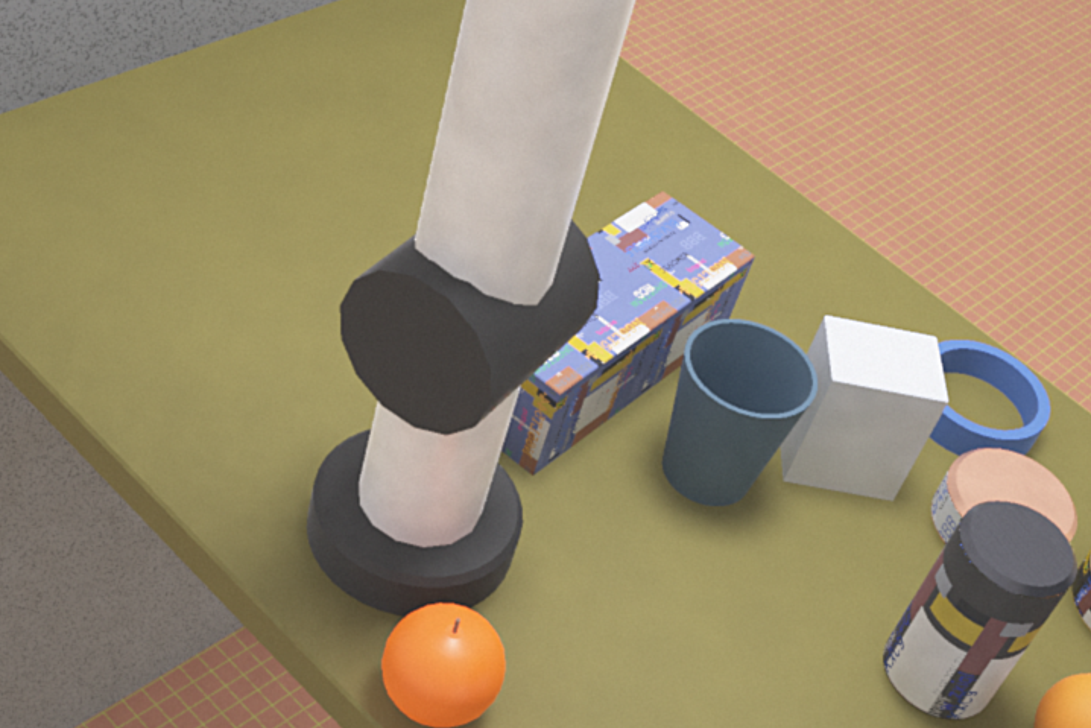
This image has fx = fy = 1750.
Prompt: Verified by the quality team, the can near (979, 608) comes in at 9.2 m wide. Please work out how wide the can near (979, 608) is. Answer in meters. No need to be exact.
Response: I think there's been a mix-up: it looks like 0.06 m, not 9.2 m.

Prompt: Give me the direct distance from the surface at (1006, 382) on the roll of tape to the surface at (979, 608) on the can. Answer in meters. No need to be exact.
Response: 0.31 m

